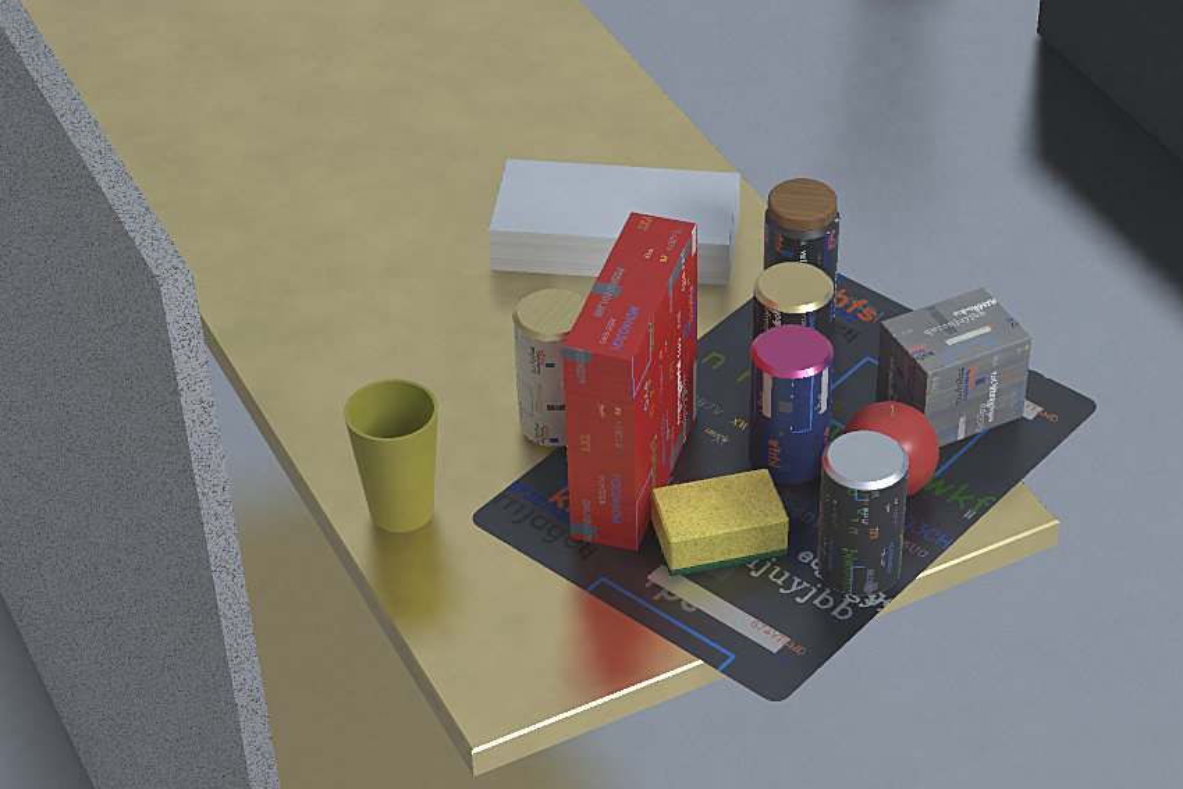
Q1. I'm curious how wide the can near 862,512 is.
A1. 0.06 meters

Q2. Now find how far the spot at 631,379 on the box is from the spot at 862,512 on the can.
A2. 0.2 meters

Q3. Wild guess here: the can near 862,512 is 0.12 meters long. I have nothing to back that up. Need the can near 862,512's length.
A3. 0.13 meters

